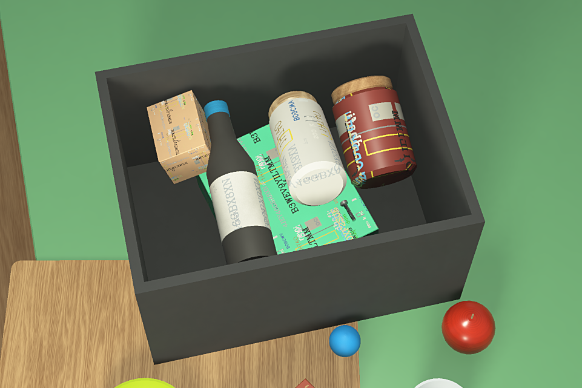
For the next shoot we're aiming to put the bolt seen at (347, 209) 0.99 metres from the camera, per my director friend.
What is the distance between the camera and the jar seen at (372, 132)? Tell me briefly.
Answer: Depth: 1.42 metres.
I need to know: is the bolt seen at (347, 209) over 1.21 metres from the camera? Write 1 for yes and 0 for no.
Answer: 1
